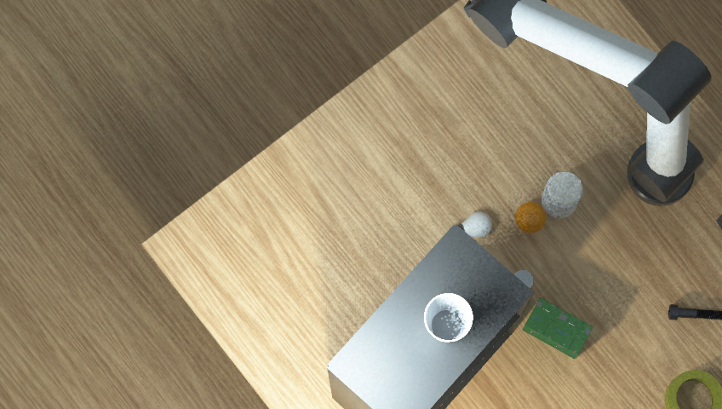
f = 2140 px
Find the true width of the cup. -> 0.08 m
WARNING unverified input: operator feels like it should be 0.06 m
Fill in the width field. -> 0.08 m
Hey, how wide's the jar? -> 0.07 m
